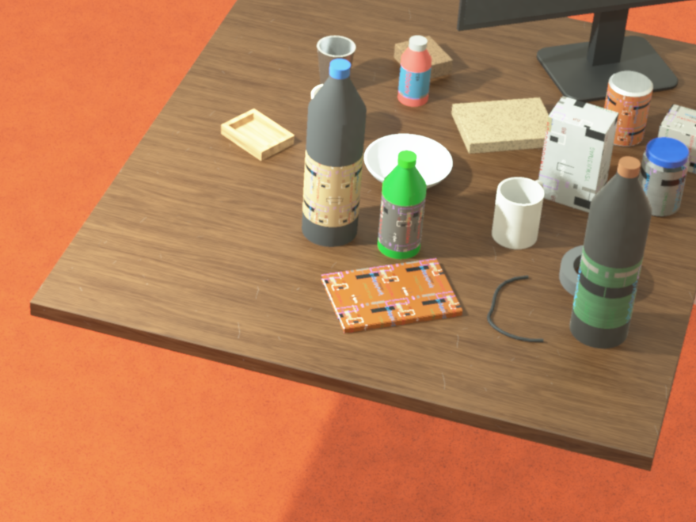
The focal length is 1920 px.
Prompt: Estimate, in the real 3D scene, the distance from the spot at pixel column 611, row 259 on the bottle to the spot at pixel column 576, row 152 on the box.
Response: 35 centimetres.

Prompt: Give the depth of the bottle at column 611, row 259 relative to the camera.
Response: 274 centimetres.

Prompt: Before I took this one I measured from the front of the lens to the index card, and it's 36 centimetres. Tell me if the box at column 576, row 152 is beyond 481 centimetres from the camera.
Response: Nope.

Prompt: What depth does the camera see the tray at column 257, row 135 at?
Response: 321 centimetres.

